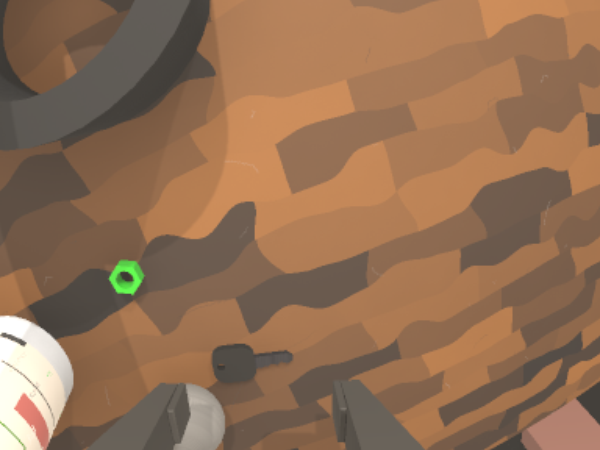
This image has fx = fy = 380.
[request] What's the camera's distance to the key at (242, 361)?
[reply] 17.5 cm.
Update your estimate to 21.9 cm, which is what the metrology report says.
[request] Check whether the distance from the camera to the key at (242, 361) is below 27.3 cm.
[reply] Yep.
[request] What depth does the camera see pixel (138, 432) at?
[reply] 10.5 cm.
